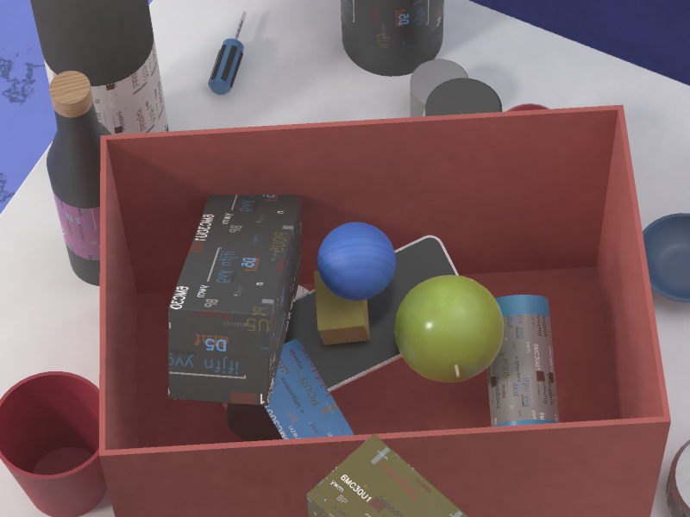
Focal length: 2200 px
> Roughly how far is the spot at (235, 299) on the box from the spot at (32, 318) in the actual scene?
I'd say 0.32 m.
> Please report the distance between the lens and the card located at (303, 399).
About 1.63 m.
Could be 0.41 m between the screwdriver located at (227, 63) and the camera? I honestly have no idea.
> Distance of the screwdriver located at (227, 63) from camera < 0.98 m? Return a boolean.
False
